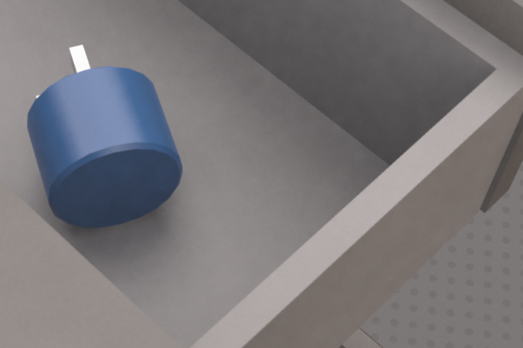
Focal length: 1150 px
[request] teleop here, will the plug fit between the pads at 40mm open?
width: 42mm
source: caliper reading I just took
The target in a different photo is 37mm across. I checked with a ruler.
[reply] no
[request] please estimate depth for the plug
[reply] 342mm
